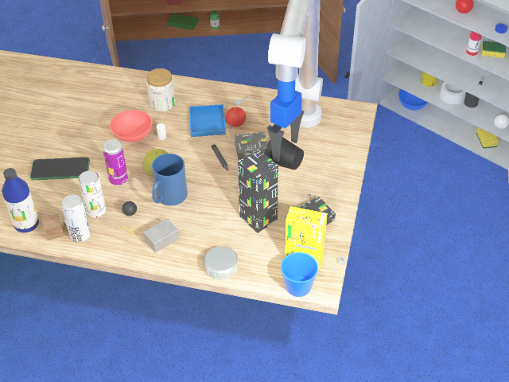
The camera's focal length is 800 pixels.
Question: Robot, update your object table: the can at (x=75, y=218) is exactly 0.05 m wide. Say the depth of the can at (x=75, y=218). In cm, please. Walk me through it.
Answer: True span ≈ 5.0 cm, as given
Opposite edges: (66, 220), (86, 215)
Span in the image = √((86 - 66)² + (220 - 215)²) = 21 px
Distance = focal length · true span / span in the image = 800 · 5.0 / 21 = 190.5 cm
